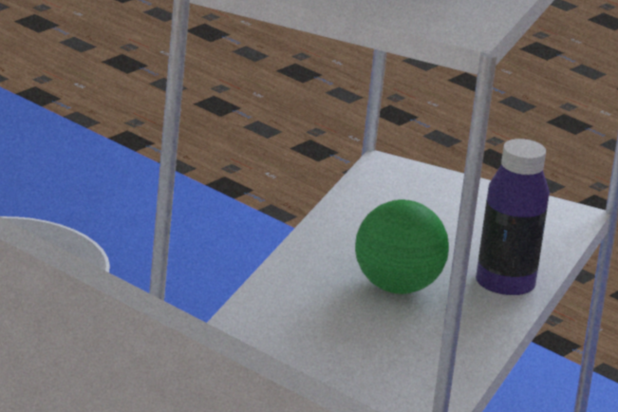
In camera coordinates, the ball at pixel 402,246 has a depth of 2.01 m.
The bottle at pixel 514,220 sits 2.03 m from the camera.
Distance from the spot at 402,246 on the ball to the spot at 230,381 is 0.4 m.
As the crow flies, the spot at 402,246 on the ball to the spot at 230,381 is 0.4 m.
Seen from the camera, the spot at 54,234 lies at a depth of 2.61 m.
